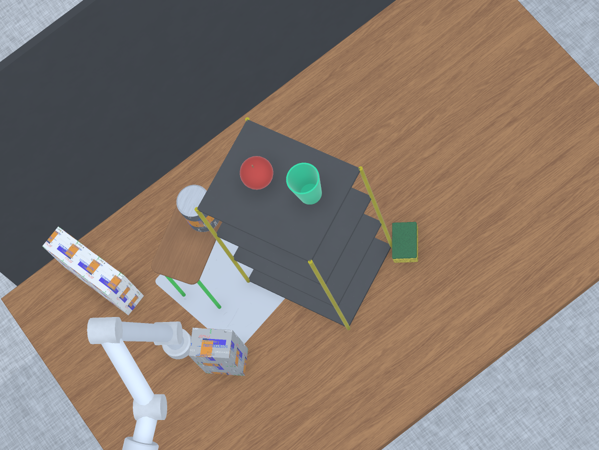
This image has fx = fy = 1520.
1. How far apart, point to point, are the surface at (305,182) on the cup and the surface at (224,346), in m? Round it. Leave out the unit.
0.5
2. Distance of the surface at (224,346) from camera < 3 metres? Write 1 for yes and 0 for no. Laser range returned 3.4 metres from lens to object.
0
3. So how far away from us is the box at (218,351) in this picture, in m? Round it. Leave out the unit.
3.4
